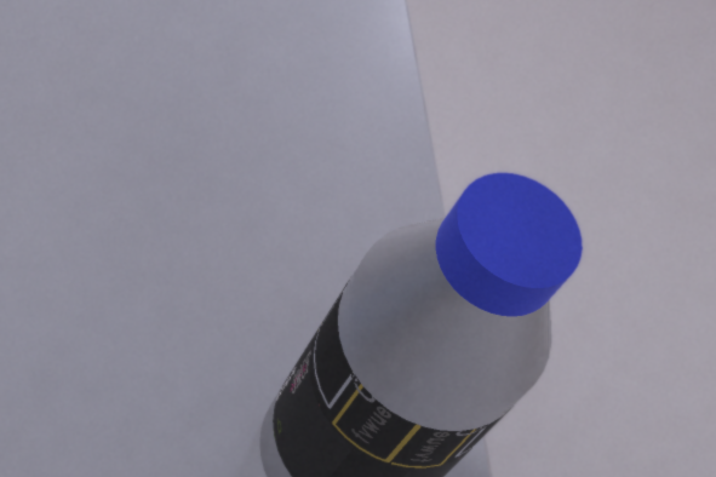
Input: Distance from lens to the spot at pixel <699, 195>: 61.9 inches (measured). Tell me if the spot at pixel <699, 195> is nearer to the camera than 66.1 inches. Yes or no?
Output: yes
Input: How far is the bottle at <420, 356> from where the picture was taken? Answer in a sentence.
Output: That's 11.8 inches.
